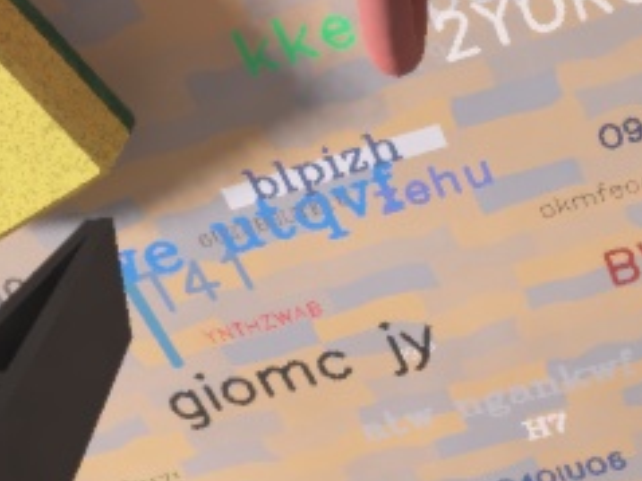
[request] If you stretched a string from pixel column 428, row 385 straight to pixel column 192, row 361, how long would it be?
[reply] 70 mm.
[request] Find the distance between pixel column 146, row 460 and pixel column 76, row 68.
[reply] 140 mm.
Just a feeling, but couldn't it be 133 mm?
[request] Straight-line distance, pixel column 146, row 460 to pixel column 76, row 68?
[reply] 140 mm.
